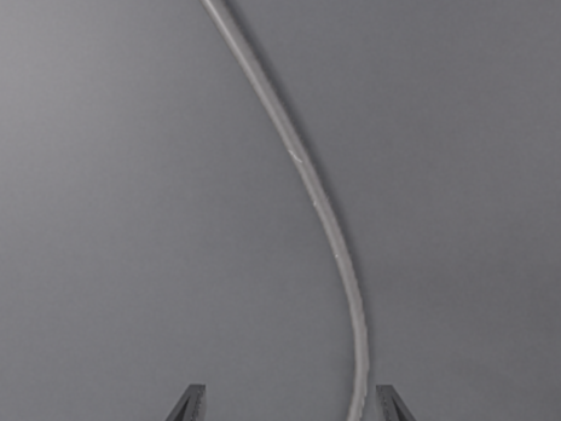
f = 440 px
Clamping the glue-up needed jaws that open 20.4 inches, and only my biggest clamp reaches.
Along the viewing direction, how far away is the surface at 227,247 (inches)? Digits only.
6.2
